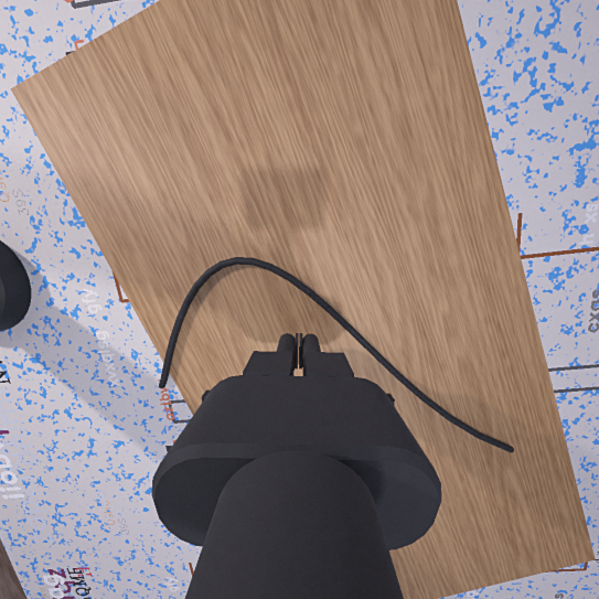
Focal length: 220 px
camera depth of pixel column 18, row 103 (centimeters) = 16.6
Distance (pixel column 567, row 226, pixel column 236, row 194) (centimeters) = 25.7
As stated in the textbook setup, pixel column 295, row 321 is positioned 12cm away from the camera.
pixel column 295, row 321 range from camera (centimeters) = 12
